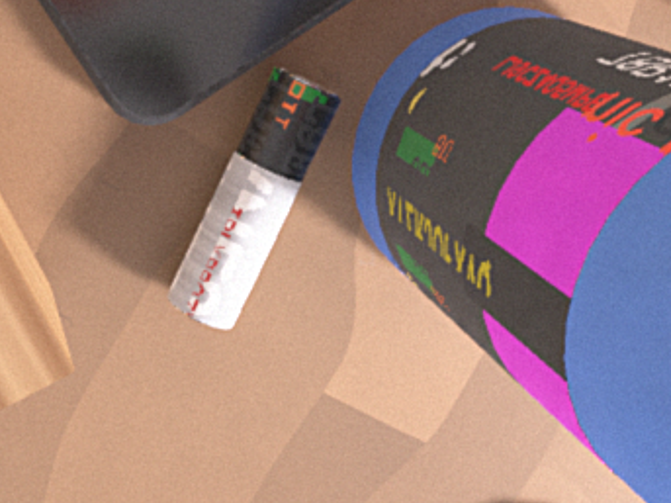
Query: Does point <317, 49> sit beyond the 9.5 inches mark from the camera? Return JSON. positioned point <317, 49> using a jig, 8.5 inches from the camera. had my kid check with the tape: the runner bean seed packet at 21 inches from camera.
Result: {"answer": false}
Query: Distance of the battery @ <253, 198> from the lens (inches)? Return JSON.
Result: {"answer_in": 8.2}
